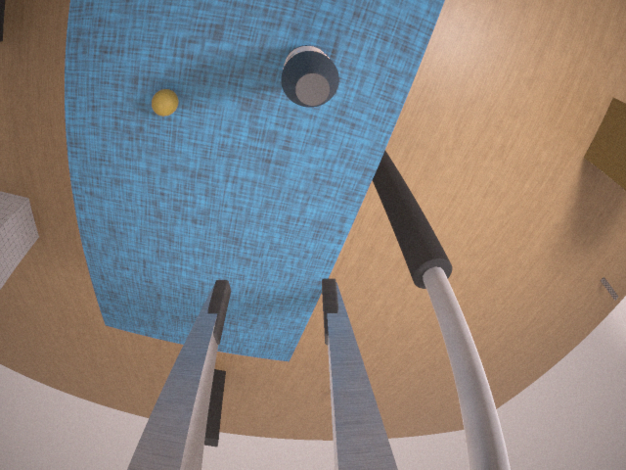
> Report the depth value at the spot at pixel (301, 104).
30.8 cm.
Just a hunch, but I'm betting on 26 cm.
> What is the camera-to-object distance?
30.8 cm.
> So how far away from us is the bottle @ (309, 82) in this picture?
25.5 cm.
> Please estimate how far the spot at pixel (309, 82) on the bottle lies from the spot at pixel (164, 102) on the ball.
23.5 cm.
